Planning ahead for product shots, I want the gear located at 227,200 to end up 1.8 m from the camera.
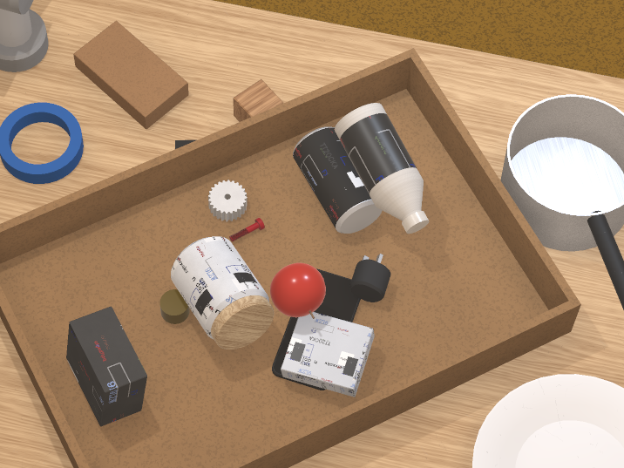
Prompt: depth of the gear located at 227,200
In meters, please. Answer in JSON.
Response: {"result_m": 2.16}

